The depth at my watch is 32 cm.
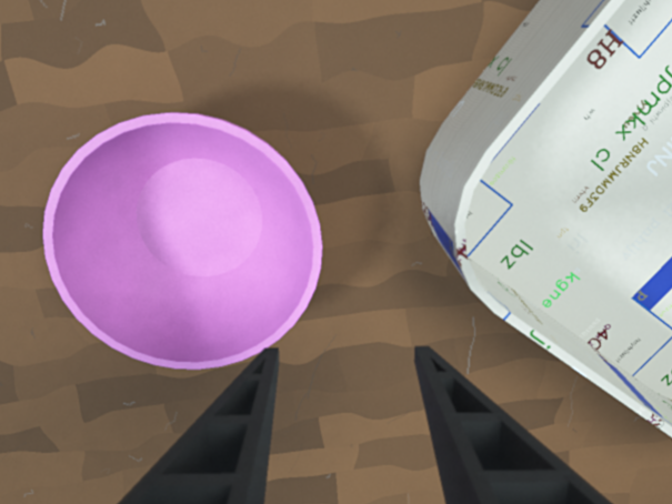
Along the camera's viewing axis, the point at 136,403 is 27.6 cm out.
